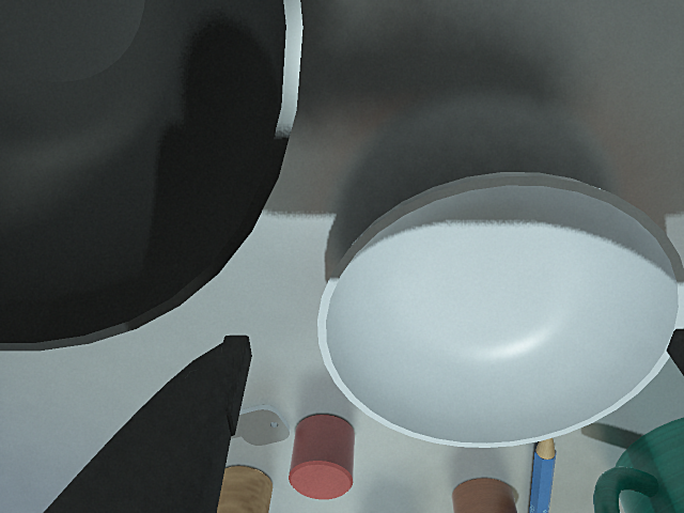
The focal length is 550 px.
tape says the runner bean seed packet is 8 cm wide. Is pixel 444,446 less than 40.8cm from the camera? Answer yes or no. yes
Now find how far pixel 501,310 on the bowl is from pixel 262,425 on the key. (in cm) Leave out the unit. 13.3
